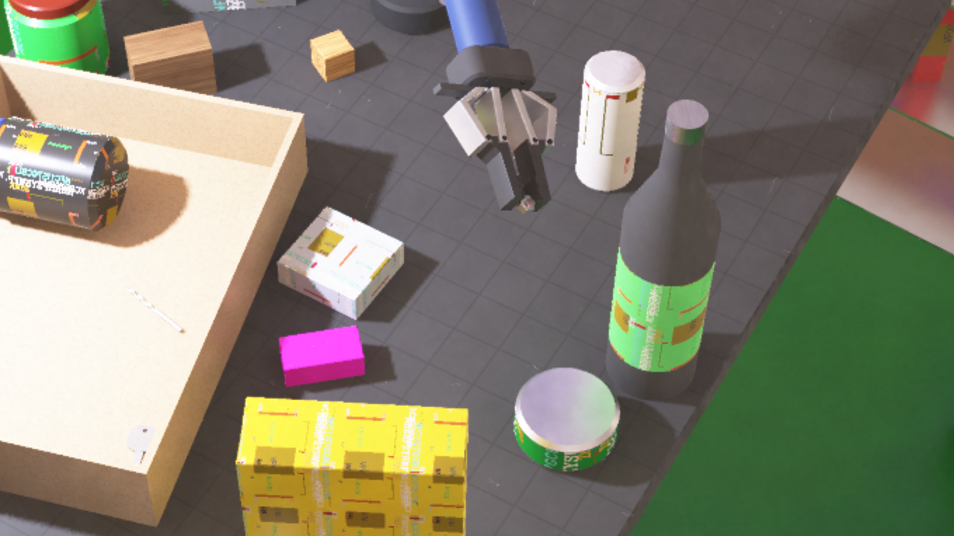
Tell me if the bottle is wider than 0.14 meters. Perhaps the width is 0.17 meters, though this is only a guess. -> No.
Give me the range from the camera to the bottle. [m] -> About 1.43 meters.
